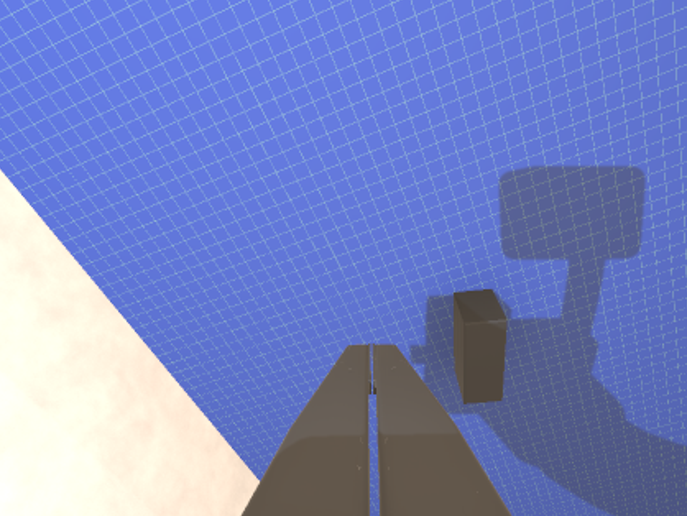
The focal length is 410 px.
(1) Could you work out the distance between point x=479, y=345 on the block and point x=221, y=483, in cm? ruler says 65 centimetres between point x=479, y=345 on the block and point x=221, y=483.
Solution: 65 centimetres.
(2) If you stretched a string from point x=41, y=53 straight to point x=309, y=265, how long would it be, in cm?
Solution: 17 centimetres.
